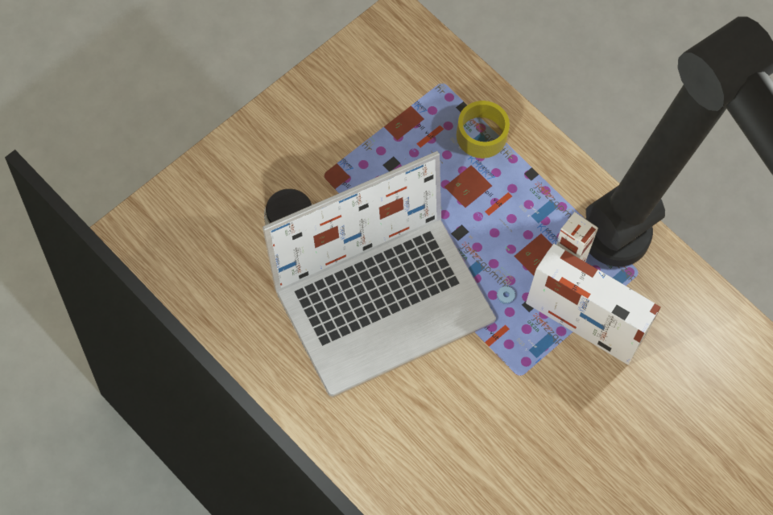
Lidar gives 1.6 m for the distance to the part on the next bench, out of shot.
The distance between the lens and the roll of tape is 2.85 m.
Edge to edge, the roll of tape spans 0.09 m.
